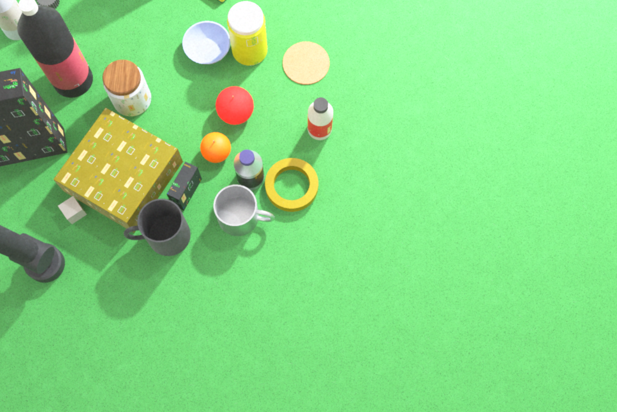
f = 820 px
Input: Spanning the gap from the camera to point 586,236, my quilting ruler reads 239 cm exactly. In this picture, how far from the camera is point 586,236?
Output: 239 cm
